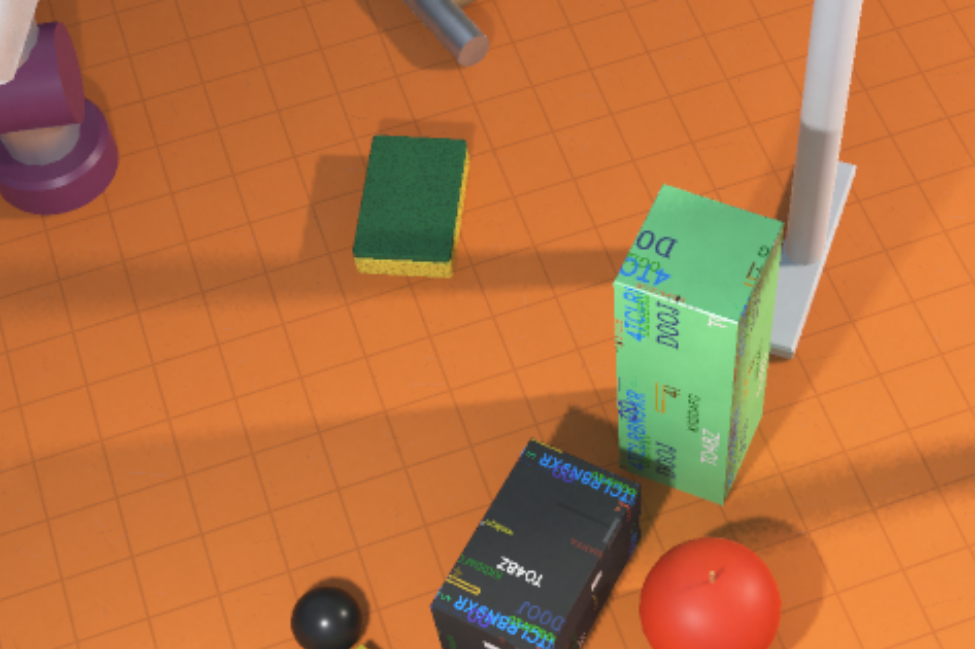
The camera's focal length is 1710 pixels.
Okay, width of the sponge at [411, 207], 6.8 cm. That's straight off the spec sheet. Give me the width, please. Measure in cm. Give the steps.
Real span ≈ 6.8 cm (given)
There's nothing to calculate: the width is 6.8 cm.
